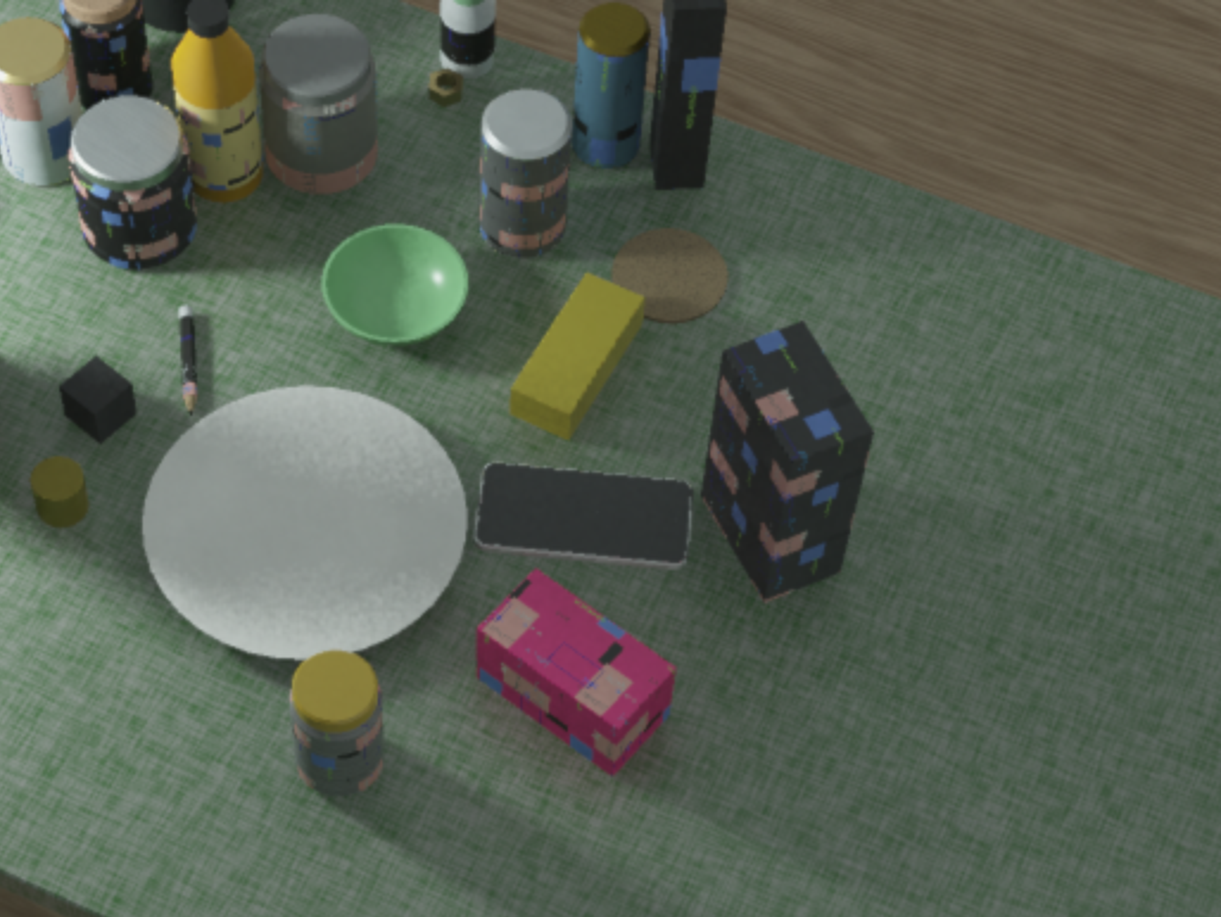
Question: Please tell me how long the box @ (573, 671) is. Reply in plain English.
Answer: About 0.13m.

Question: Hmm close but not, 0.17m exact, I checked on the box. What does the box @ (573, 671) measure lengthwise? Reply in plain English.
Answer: It's 0.17m long.

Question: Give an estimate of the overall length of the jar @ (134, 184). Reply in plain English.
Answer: It's 0.16m long.

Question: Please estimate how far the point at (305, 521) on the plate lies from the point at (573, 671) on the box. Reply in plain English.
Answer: 0.32m

